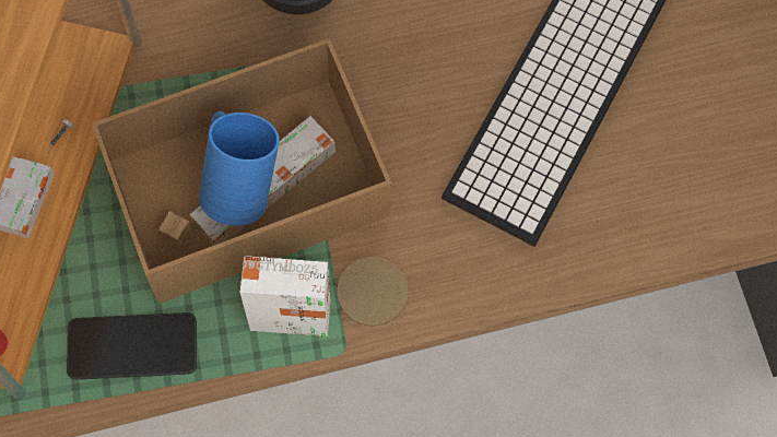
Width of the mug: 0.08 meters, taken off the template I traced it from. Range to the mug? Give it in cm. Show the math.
Actual span = 8.0 cm, as given
Edge pixels: (204, 163), (272, 174)
Span in the image = √((272 − 204)² + (174 − 163)²) = 69 px
Focal length ≈ 1540 px
Distance from the camera = focal length × actual span ÷ span in the image = 1540 × 8.0 ÷ 69 = 178.6 cm
